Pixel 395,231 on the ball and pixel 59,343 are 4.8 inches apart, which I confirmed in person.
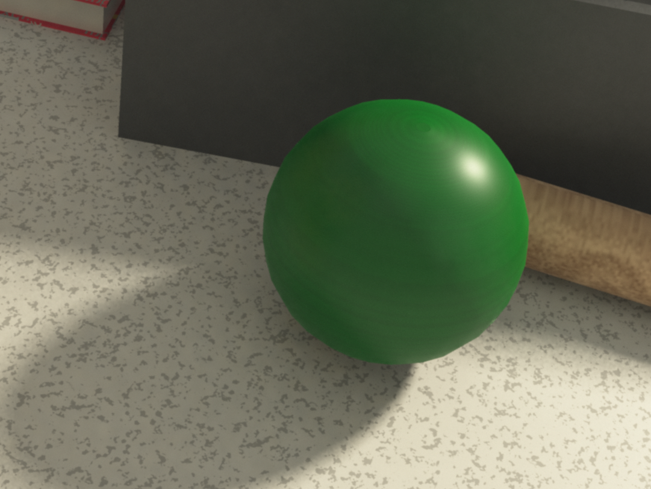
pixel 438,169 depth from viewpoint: 13.7 inches
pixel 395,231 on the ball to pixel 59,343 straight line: 4.8 inches
